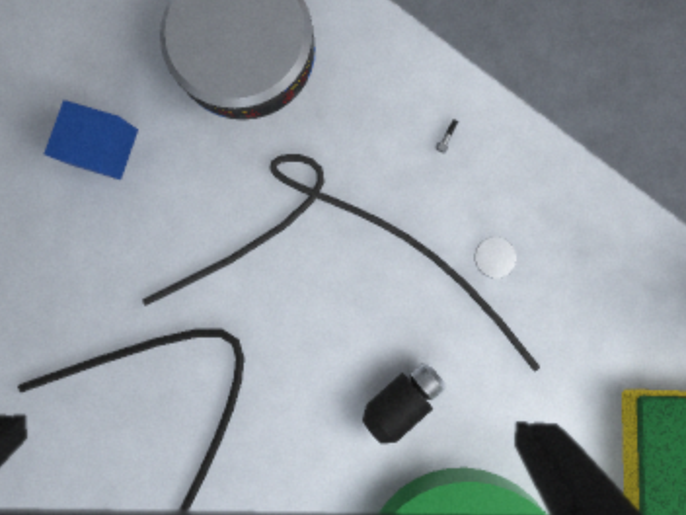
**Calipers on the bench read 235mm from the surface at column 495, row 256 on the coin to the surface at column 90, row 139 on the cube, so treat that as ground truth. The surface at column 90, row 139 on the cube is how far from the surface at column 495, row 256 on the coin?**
235mm

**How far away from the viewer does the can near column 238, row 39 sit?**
327mm

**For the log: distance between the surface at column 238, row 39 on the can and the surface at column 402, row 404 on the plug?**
214mm

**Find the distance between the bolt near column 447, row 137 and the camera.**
354mm

